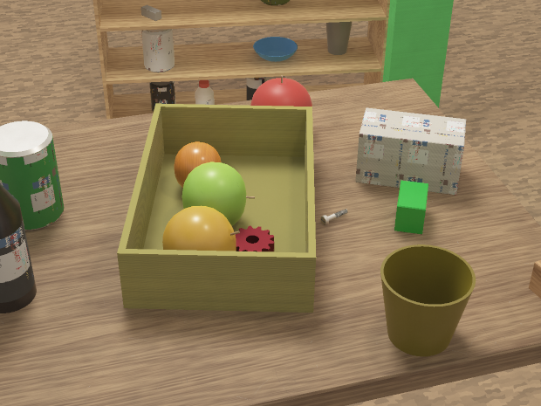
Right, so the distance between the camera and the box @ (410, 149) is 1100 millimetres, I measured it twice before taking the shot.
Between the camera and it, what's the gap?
It's 1100 millimetres away.
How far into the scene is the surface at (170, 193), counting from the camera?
1119 millimetres.
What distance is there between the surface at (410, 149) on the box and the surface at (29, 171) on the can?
It comes to 458 millimetres.
